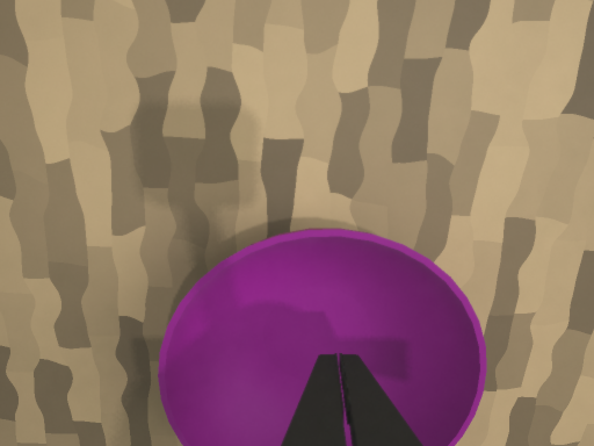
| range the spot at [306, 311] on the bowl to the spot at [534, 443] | 17.3 cm |
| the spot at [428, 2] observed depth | 17.6 cm |
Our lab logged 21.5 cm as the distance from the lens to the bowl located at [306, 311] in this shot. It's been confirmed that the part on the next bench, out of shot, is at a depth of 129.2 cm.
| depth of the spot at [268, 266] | 19.8 cm |
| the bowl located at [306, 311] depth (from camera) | 21.5 cm |
